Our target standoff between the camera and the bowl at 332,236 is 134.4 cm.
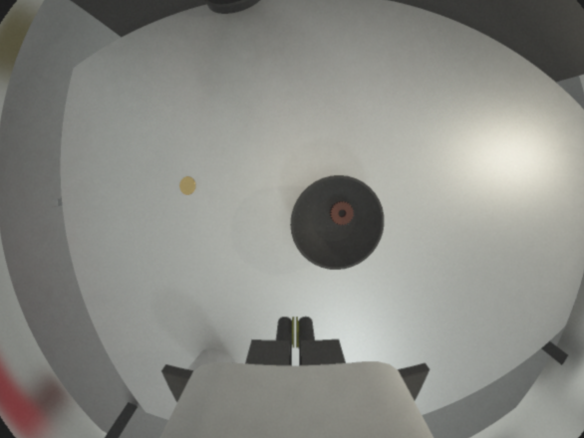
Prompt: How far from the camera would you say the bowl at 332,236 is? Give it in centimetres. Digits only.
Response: 25.5

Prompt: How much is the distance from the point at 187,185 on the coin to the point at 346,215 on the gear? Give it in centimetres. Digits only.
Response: 19.2

